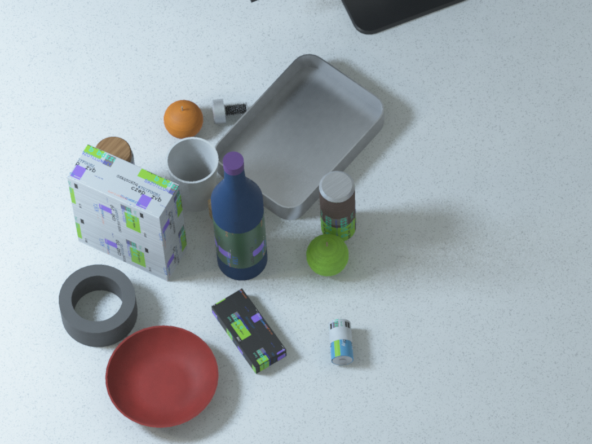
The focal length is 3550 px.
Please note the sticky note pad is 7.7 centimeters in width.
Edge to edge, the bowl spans 17 centimeters.
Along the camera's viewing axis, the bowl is 524 centimeters out.
